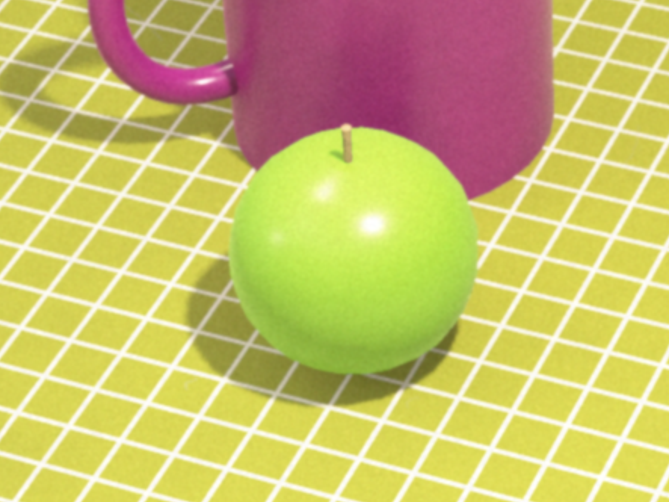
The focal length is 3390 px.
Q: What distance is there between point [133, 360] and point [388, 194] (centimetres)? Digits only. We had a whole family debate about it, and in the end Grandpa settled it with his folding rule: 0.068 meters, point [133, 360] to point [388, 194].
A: 6.8
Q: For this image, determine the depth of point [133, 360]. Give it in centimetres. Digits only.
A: 67.6
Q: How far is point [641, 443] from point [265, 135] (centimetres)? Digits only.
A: 11.3
